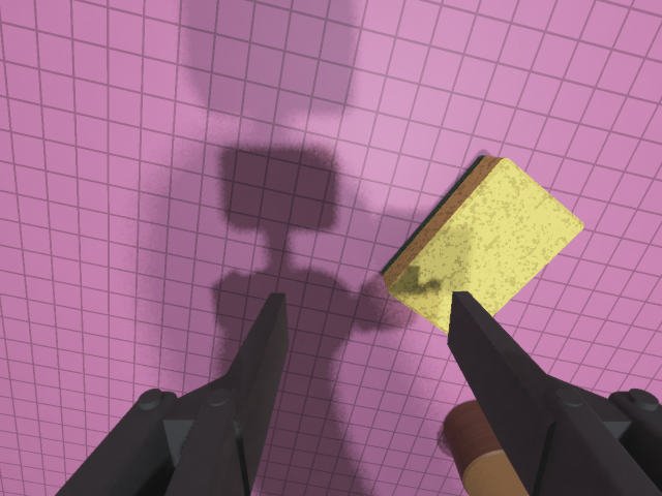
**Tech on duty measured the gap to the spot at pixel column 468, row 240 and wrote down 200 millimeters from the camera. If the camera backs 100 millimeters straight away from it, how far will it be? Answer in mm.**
300 millimeters

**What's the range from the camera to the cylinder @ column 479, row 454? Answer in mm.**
241 millimeters

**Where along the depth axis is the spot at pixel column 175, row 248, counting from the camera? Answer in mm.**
243 millimeters

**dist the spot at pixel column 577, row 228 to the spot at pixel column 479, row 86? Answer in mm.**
107 millimeters

